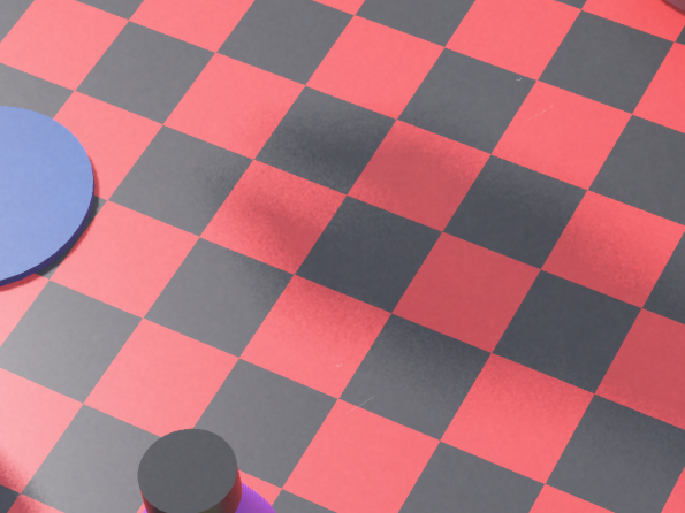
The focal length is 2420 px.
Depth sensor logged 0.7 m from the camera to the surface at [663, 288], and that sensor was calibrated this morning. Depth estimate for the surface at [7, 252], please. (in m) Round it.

0.72 m.

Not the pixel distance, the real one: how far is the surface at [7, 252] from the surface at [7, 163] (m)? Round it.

I get 0.03 m.

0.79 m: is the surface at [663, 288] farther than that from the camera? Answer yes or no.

No.

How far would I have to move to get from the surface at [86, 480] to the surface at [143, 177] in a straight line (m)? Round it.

Straight line: 0.11 m.

